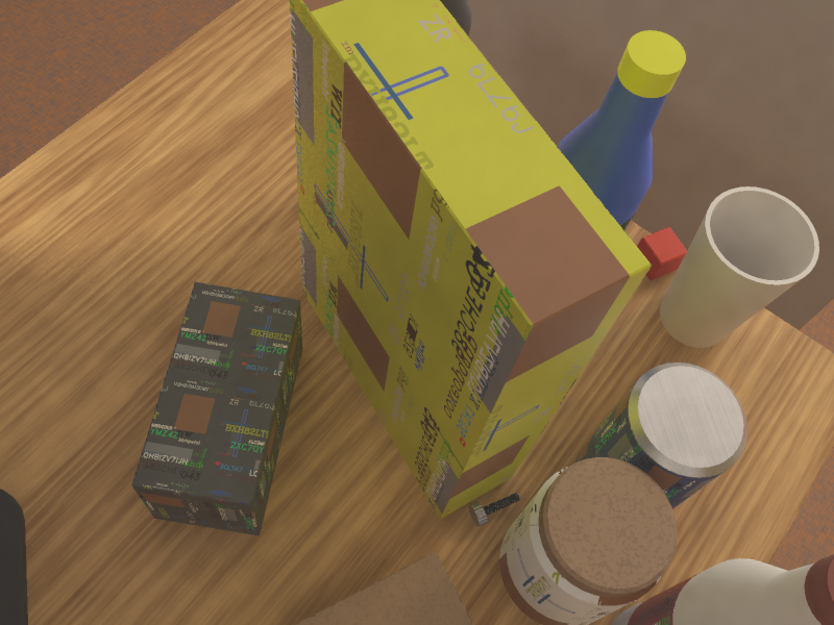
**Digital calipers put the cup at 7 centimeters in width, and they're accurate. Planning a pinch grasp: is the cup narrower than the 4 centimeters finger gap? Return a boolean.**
False

